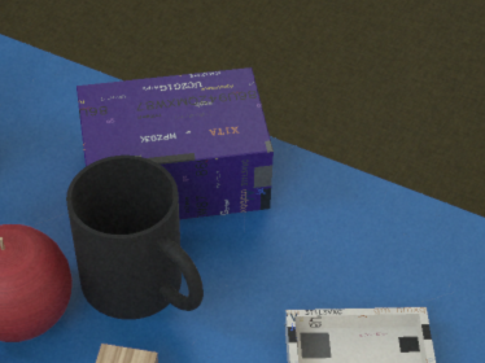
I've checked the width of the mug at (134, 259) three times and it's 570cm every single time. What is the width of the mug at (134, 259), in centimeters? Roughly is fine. That 570cm doesn't fit this picture. I'd estimate 7cm.
